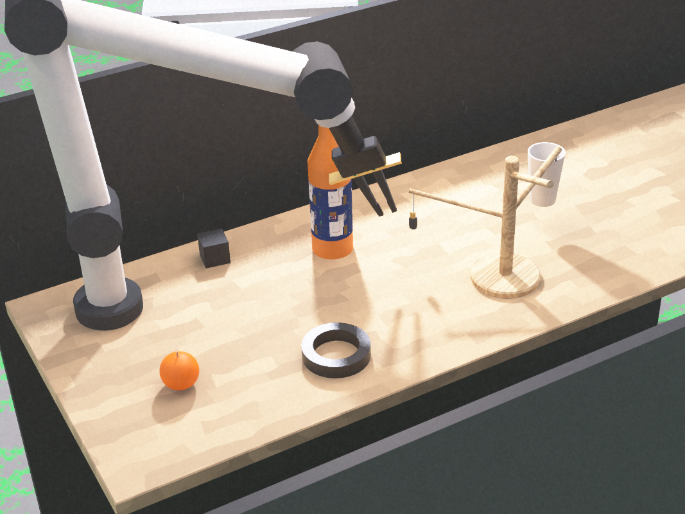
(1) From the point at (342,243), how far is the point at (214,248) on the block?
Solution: roughly 23 centimeters
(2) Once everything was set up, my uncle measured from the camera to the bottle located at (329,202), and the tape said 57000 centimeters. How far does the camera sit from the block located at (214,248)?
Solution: roughly 220 centimeters
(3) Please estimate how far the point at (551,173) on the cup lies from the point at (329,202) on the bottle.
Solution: roughly 40 centimeters
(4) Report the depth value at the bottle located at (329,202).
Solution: I think there's been a mix-up: it looks like 216 centimeters, not 57000 centimeters.
